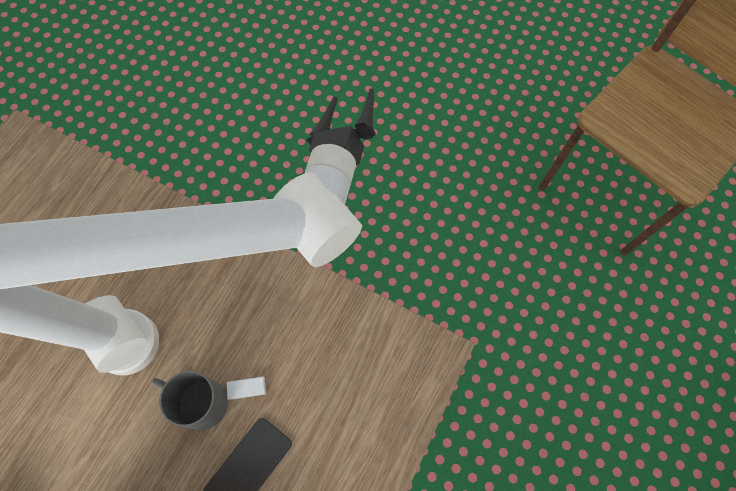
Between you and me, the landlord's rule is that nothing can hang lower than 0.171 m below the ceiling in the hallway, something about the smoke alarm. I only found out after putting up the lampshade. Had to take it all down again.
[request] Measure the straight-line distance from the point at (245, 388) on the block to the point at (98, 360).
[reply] 0.248 m
